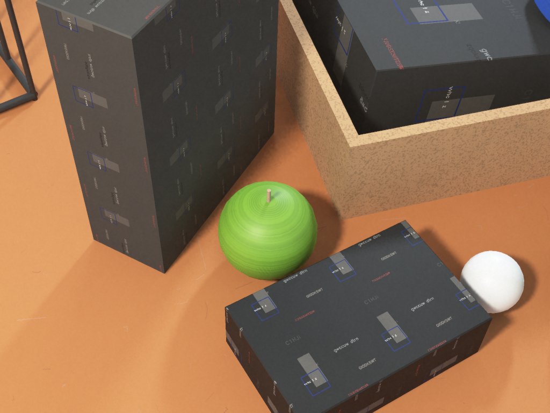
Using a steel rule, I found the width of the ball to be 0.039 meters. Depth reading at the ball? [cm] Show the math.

Real size = 3.9 cm (your figure)
Edges: (474, 256), (515, 303)
Size in the image = √((515 − 474)² + (303 − 256)²) = 62 px
Focal length ≈ 800 px
Distance from the camera = focal length × real size ÷ size in the image = 800 × 3.9 ÷ 62 = 50.3 cm
